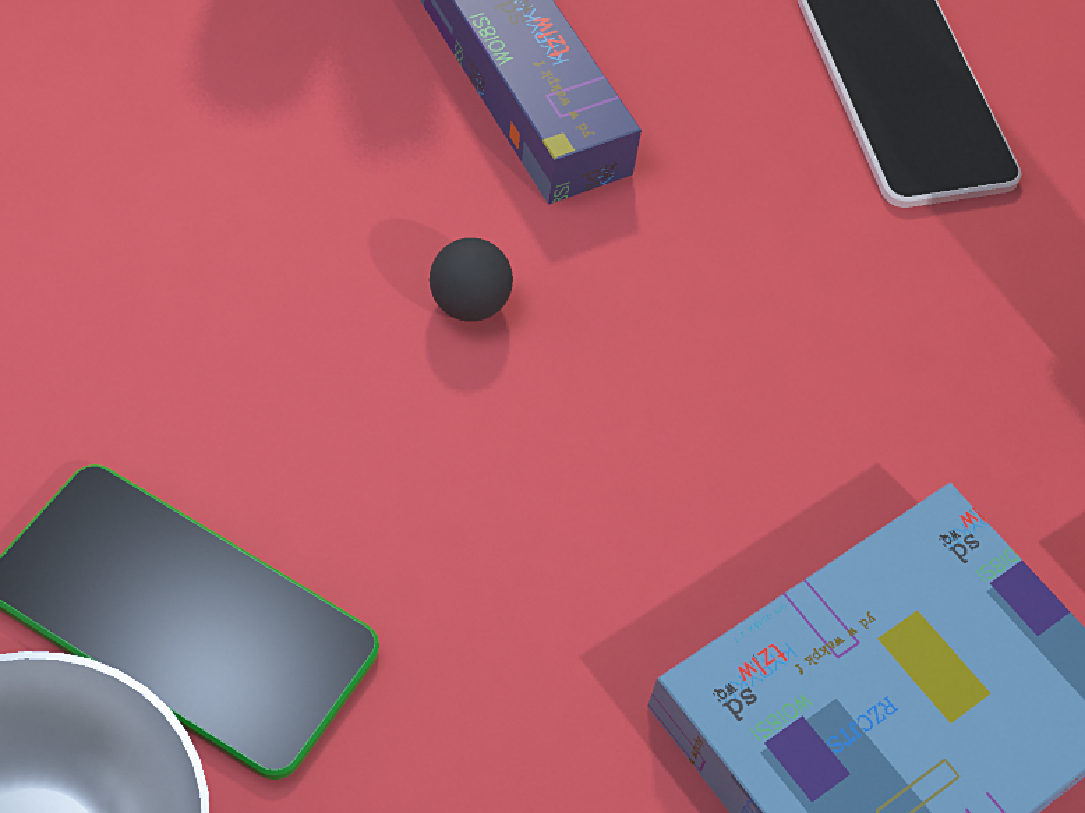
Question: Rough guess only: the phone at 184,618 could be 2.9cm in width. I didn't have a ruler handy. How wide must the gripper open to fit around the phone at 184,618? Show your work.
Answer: Depth ≈ 74.1 cm
Edges: (138, 681), (228, 541)
Span in pixels = √((228 − 138)² + (681 − 541)²) = 166 px
Focal length ≈ 1760 px
Physical span = depth × span in pixels / focal length = 74.1 × 166 / 1760 = 7.0 cm
